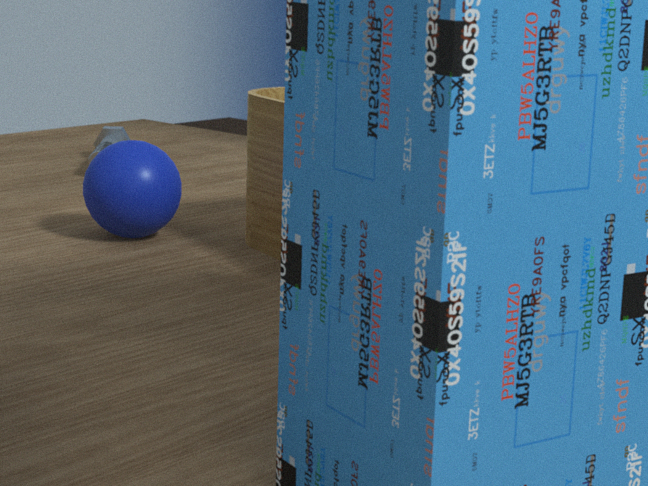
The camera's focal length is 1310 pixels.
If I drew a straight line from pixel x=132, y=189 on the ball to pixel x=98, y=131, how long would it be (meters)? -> around 0.336 m
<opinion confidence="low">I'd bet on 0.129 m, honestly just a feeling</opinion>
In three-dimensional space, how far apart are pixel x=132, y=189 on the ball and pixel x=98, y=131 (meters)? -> around 0.336 m
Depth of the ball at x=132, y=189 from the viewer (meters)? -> around 0.555 m
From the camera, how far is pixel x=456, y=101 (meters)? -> around 0.243 m
